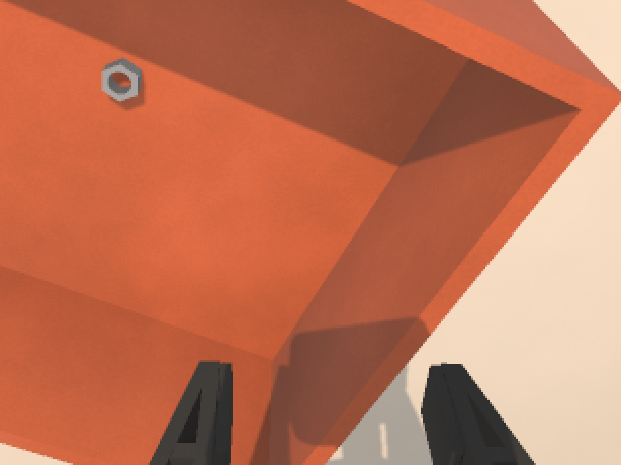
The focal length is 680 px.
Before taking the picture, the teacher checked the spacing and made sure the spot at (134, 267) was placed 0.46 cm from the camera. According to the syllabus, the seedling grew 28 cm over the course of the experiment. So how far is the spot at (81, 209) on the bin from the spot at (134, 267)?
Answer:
about 2.7 cm
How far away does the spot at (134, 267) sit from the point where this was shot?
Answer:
That 0.46 cm doesn't fit this picture. I'd estimate 21.9 cm.
